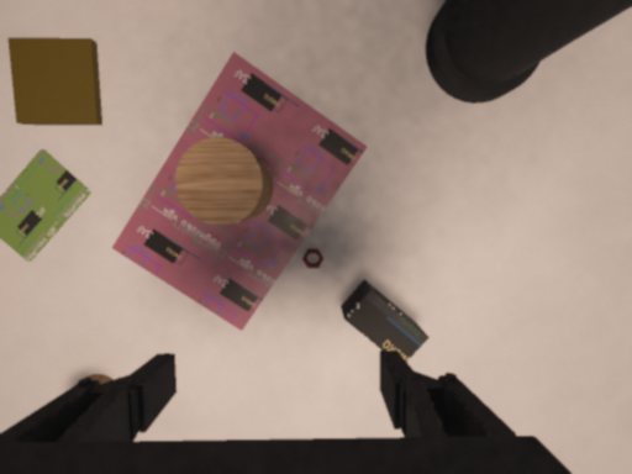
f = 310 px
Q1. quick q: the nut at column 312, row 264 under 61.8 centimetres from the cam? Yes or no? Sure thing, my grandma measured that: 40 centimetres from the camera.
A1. yes

